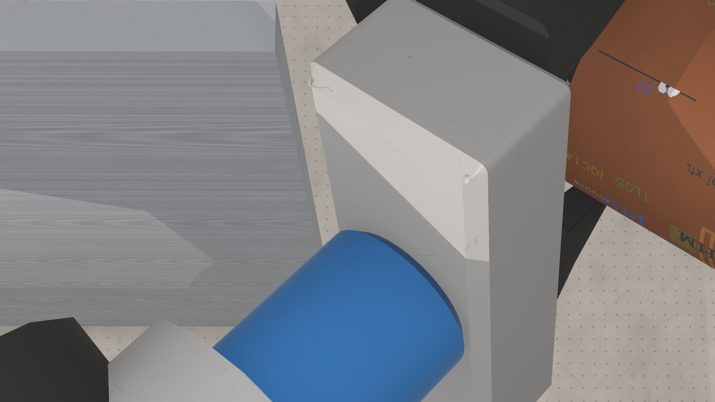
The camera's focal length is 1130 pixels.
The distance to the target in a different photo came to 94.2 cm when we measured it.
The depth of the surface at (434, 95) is 26.2 cm.
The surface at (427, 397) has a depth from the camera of 35.6 cm.
